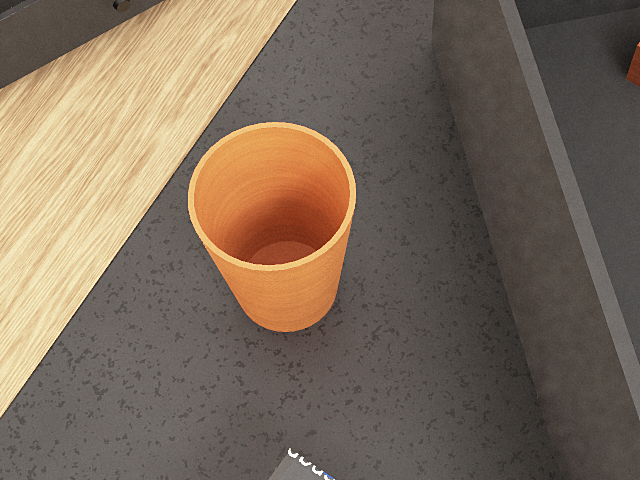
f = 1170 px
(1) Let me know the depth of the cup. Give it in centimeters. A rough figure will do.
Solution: approximately 66 cm
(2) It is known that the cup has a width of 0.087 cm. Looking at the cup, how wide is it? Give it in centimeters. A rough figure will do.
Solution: 0.087 cm can't be right. It looks like about 8 cm.
